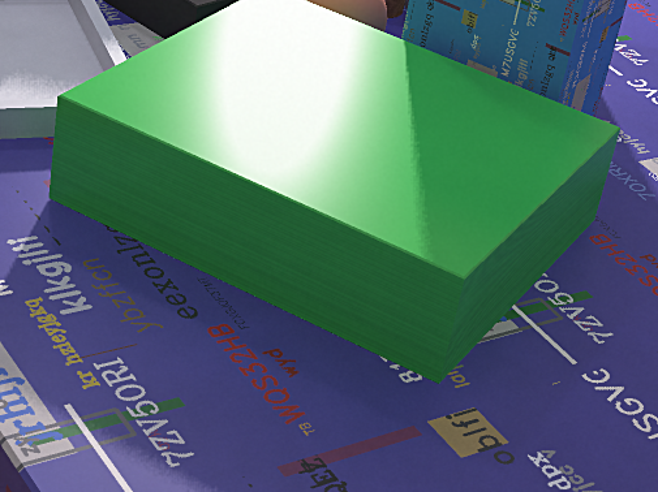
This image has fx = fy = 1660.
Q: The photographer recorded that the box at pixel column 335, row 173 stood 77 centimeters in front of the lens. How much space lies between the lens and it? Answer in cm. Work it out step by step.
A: Depth ≈ 77.0 cm (from the question)
Answer: 77.0 cm
